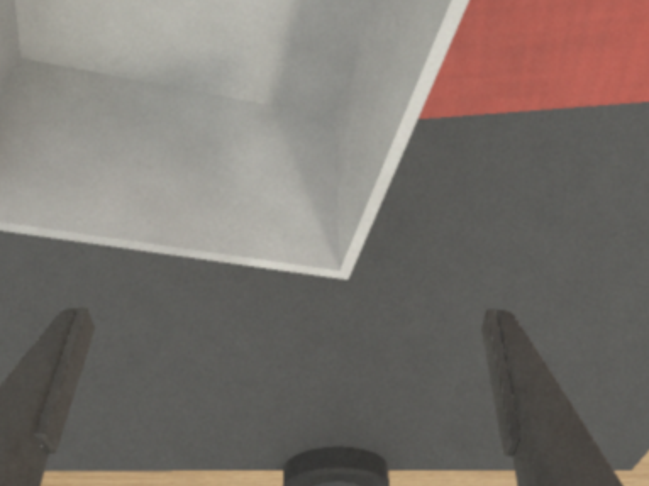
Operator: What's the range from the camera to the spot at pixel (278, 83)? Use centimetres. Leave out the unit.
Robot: 28.1
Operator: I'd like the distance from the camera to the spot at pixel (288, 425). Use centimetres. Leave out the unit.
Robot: 52.4
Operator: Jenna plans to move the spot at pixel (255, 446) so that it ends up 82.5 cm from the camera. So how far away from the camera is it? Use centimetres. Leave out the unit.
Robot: 55.1
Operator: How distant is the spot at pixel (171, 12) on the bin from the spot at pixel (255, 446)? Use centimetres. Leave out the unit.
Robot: 38.6
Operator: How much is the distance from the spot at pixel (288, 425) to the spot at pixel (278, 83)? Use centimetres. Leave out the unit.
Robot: 31.9
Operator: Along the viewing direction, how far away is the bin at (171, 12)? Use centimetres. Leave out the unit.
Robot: 25.7
